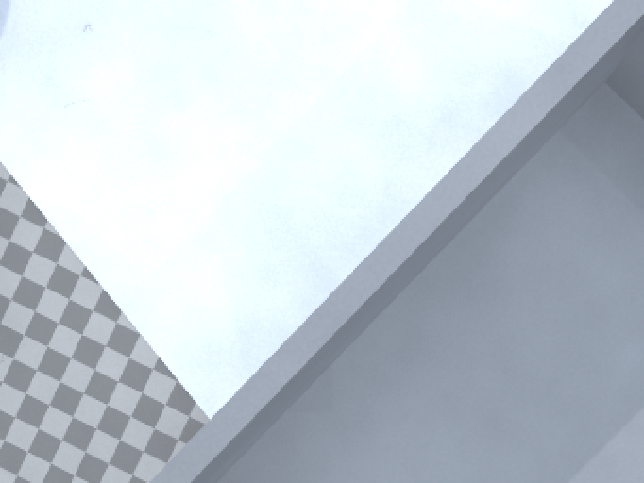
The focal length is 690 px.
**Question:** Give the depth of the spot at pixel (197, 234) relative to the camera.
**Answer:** Approximately 22.4 cm.

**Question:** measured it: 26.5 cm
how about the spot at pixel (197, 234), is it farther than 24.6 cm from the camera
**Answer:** Yes.

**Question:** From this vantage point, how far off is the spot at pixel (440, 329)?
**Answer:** Approximately 24.1 cm.

